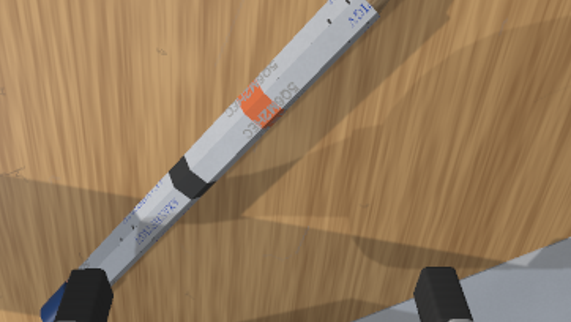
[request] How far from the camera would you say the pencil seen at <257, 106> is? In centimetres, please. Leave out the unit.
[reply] 11.2
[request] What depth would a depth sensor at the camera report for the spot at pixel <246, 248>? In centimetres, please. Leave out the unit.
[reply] 14.2
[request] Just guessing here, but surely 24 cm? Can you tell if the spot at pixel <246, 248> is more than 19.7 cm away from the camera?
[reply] no
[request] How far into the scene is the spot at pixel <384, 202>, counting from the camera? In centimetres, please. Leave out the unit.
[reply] 13.7
